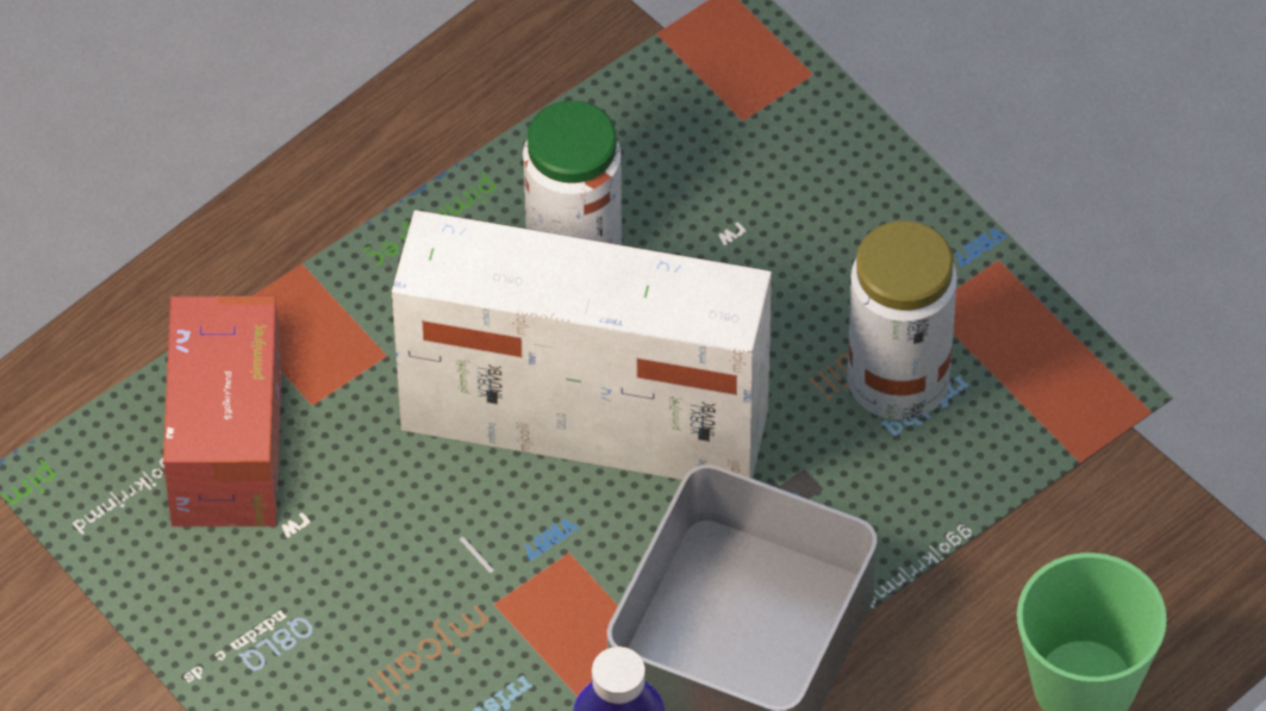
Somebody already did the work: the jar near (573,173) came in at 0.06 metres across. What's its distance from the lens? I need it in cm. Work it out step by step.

Physical span ≈ 6.0 cm (as stated)
Edge pixels: (524, 173), (619, 173)
Span in the image = 619 − 524 = 95 px
Focal length ≈ 6290 px
Distance from the camera = focal length × physical span / span in the image = 6290 × 6.0 / 95 = 397.3 cm
